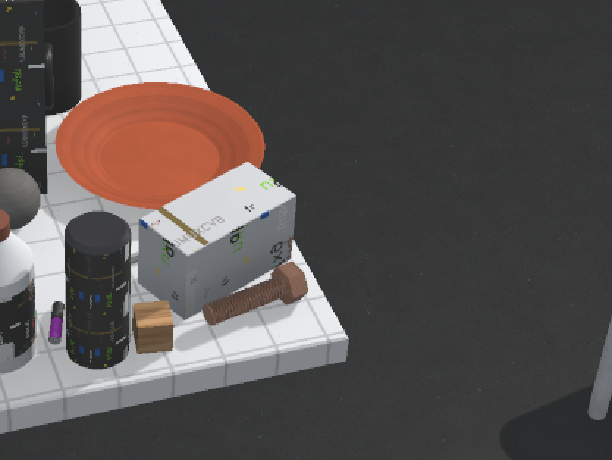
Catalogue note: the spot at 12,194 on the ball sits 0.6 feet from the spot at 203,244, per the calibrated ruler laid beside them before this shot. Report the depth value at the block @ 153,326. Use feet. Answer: That's 4.4 feet.
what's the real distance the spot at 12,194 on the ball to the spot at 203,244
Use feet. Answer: No need to estimate: it's 0.6 feet.
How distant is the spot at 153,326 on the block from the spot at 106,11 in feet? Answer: It comes to 1.6 feet.
